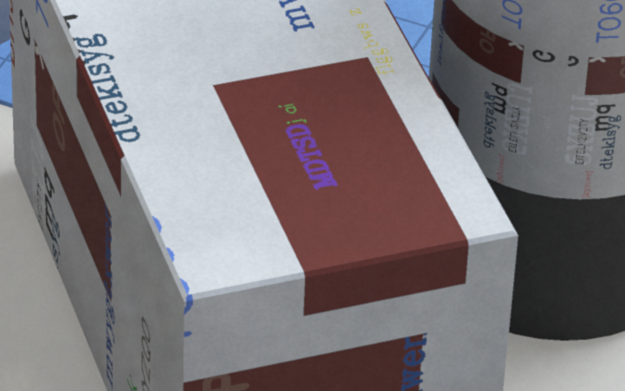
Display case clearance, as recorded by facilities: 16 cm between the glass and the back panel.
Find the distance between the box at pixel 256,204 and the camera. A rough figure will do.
65 cm

